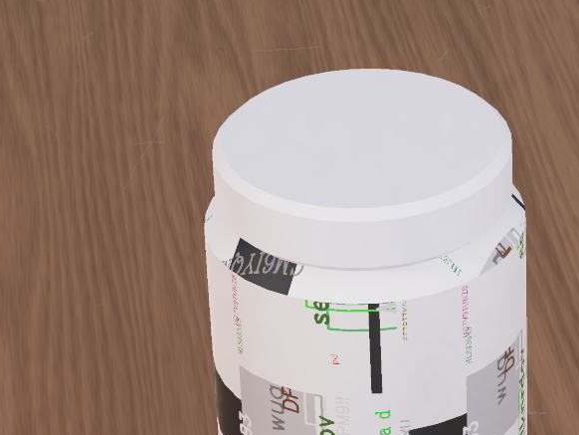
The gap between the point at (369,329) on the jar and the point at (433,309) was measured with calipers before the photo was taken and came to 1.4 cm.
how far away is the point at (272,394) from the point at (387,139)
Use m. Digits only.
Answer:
0.06
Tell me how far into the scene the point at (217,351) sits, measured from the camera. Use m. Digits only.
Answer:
0.697
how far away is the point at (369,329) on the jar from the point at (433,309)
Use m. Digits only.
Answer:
0.014
